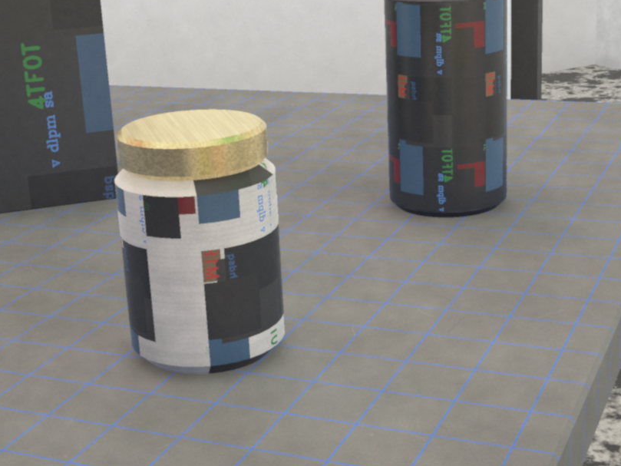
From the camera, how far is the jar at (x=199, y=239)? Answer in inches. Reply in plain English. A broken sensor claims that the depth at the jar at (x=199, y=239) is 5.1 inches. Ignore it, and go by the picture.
The z-distance from the camera to the jar at (x=199, y=239) is 18 inches.
